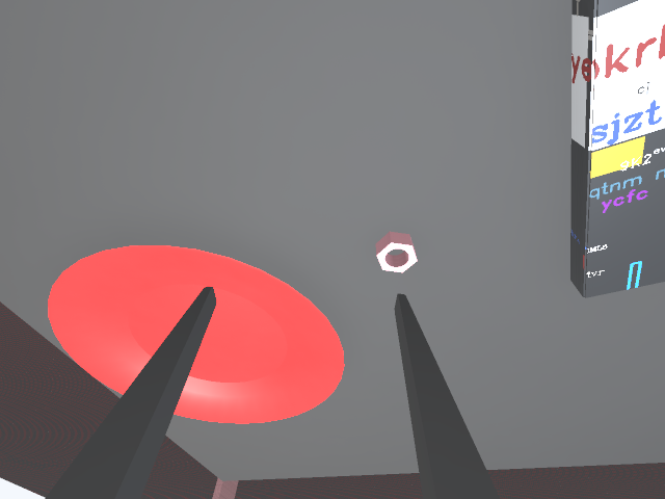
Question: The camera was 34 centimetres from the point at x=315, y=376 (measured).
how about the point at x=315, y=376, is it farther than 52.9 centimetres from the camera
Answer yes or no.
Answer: No

